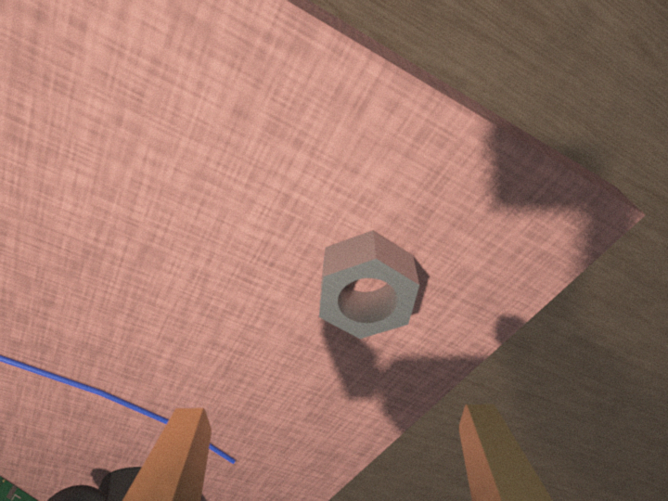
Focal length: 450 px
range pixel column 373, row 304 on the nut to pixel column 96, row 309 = 13 centimetres
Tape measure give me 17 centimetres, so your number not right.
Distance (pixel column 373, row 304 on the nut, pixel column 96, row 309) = 17 centimetres
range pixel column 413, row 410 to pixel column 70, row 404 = 25 centimetres
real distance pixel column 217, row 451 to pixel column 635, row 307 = 156 centimetres
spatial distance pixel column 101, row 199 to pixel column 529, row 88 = 109 centimetres
